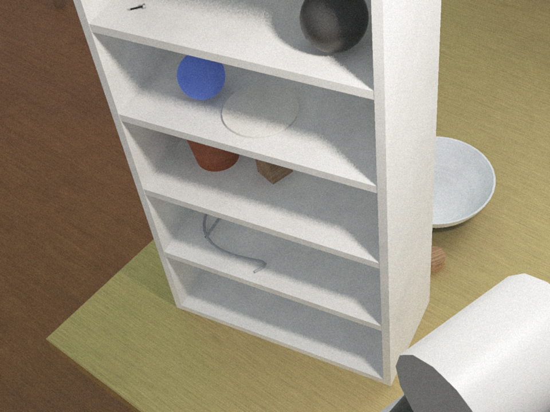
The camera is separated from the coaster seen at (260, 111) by 100.1 centimetres.
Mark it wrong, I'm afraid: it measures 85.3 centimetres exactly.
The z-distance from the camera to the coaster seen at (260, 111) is 85.3 centimetres.
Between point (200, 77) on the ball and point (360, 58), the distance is 18.8 centimetres.
